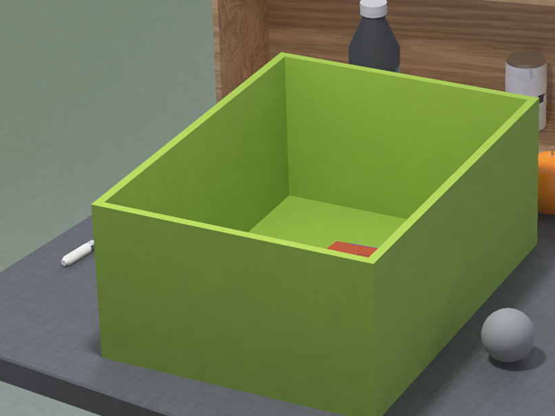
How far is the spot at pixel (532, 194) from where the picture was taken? approx. 2.78 meters
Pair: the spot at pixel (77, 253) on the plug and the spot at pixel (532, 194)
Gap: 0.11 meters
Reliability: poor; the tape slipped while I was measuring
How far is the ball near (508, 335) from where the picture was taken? approx. 2.57 meters
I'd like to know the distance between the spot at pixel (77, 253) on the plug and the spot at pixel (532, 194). approx. 0.48 meters
